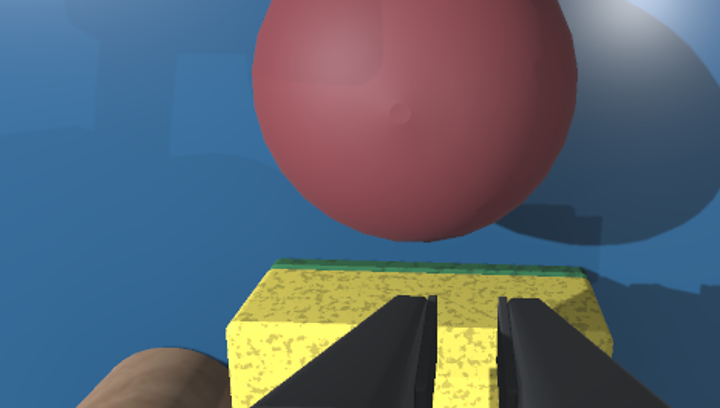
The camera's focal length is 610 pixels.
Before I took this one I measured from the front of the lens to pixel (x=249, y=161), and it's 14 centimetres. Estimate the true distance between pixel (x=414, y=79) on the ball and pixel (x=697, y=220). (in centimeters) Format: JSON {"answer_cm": 8.6}
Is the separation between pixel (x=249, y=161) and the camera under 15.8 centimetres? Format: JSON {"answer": true}
